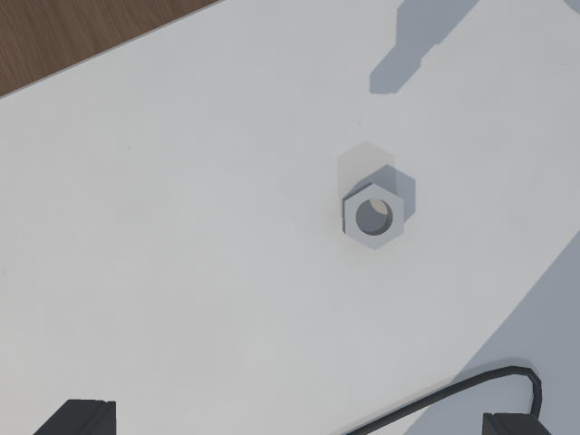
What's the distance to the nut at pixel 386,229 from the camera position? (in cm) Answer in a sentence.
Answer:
The nut at pixel 386,229 has a depth from the camera of 28.3 centimetres.
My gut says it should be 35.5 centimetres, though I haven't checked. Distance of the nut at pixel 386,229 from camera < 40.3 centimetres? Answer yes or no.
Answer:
yes
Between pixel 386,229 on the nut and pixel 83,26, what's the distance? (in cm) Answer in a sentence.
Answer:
The straight-line distance between pixel 386,229 on the nut and pixel 83,26 is 116.2 centimetres.
